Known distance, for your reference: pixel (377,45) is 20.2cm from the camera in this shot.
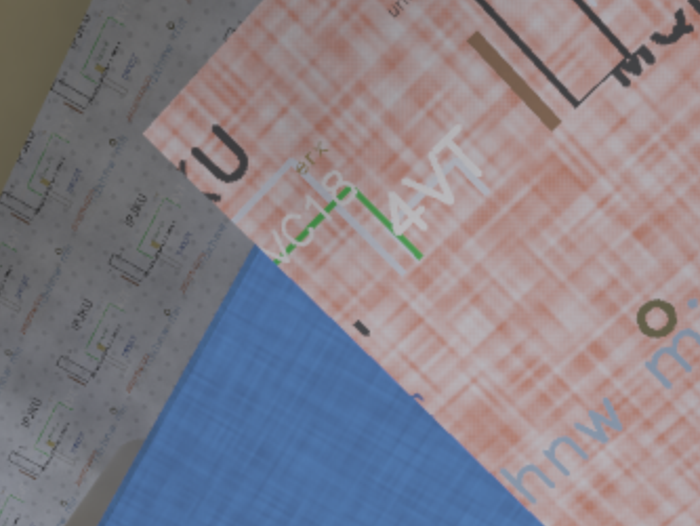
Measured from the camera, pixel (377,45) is 20.2cm away.
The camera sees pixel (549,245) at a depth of 20.8cm.
